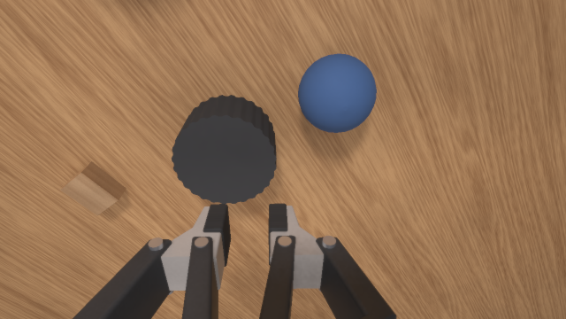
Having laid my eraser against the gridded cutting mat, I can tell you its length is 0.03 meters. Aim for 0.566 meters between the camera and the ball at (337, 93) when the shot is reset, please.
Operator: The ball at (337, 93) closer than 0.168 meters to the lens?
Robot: Yes.
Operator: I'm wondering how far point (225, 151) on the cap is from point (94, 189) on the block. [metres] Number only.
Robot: 0.094
